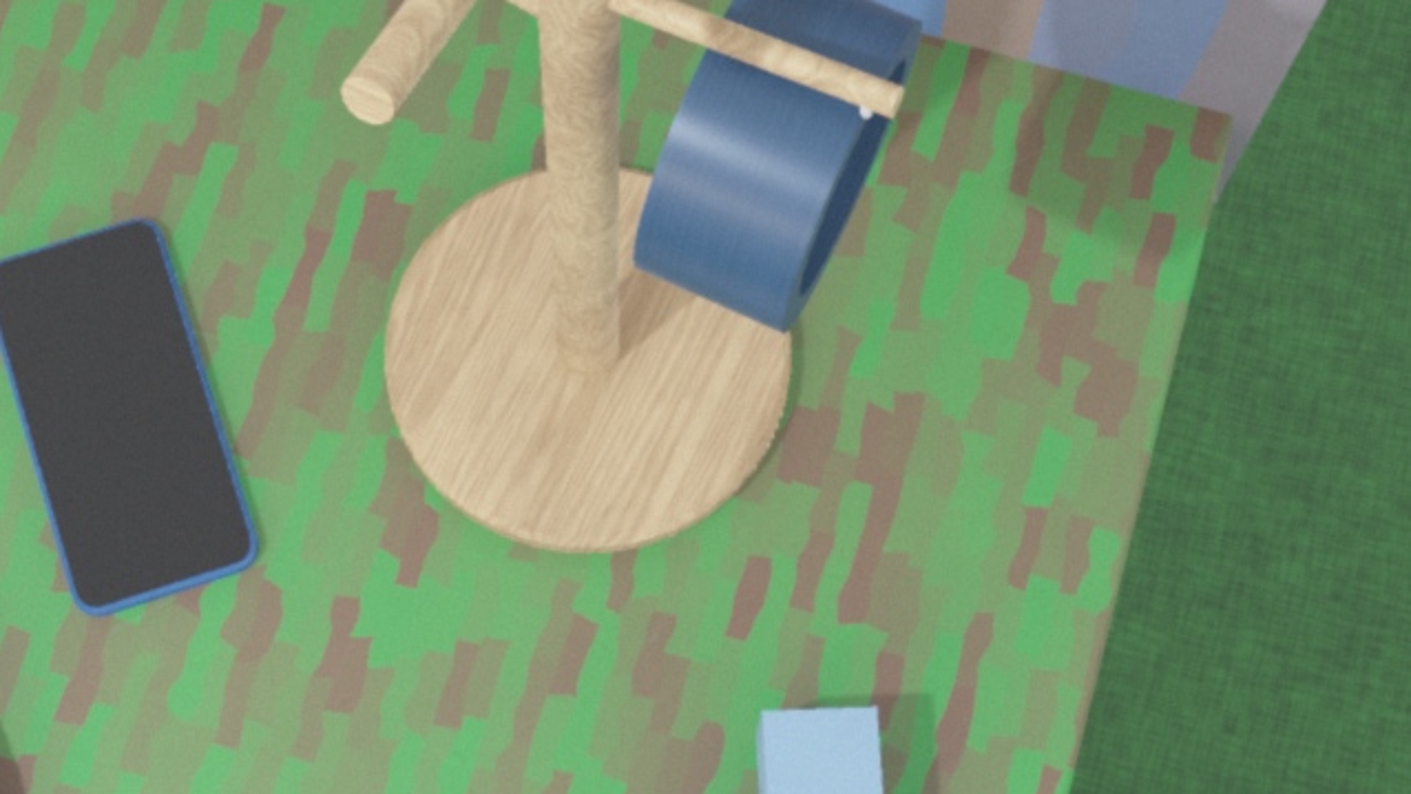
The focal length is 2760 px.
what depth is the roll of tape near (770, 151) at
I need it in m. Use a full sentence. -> The camera is separated from the roll of tape near (770, 151) by 0.768 meters.
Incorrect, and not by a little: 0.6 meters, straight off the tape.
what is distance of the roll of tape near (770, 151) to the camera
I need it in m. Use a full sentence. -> The distance between the lens and the roll of tape near (770, 151) is 0.6 meters.
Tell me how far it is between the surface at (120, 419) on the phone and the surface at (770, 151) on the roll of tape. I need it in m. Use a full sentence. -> In the real scene, the surface at (120, 419) on the phone and the surface at (770, 151) on the roll of tape are separated by 0.303 meters, point to point.
